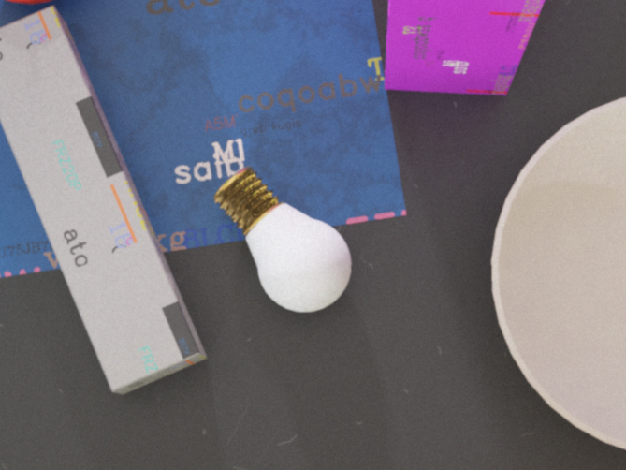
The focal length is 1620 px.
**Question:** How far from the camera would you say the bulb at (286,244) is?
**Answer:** In camera coordinates, the bulb at (286,244) has a depth of 771 mm.

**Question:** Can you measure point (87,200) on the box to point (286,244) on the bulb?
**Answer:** Straight-line distance, point (87,200) on the box to point (286,244) on the bulb: 99 mm.

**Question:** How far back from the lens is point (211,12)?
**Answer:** The camera sees point (211,12) at a depth of 832 mm.

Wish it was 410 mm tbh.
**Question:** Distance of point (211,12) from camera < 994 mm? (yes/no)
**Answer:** yes

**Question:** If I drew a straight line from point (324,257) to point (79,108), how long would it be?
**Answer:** A string stretched from point (324,257) to point (79,108) would measure 141 mm.

